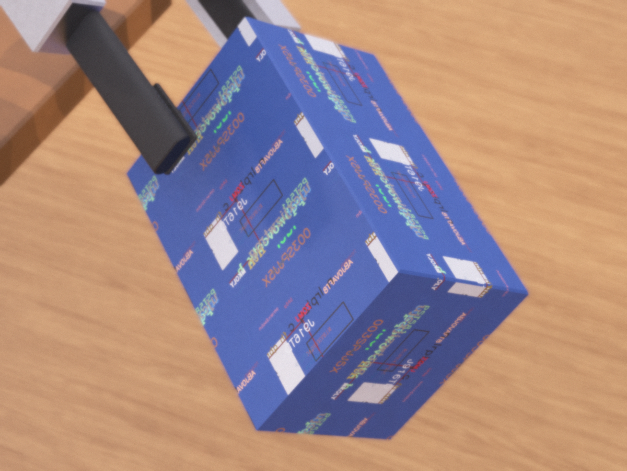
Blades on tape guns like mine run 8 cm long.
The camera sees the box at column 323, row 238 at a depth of 56.4 cm.
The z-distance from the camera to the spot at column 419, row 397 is 60.6 cm.
